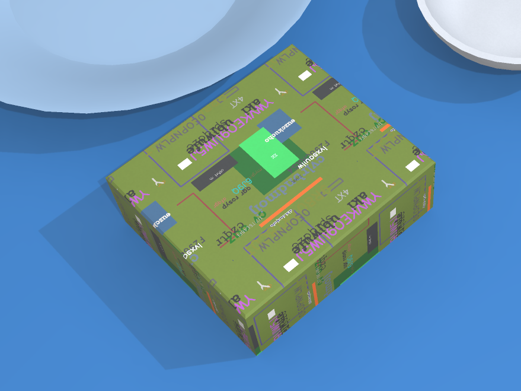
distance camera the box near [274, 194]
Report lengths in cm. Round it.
33
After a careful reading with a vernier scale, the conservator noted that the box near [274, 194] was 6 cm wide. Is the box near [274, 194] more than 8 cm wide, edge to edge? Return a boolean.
false
